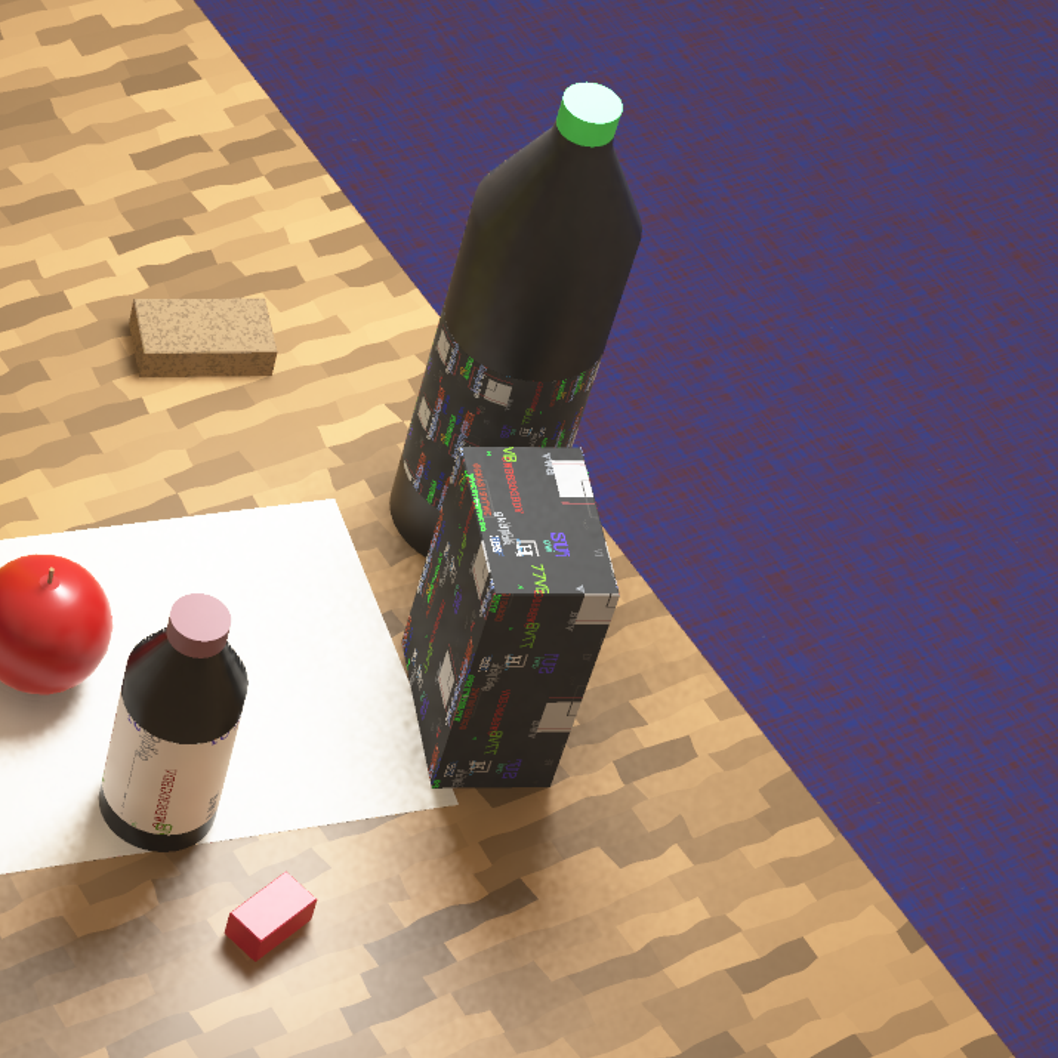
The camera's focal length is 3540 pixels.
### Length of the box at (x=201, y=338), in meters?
0.08 meters.

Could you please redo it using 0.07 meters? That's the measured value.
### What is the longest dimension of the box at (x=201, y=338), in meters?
0.07 meters.

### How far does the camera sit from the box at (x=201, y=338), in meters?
1.73 meters.

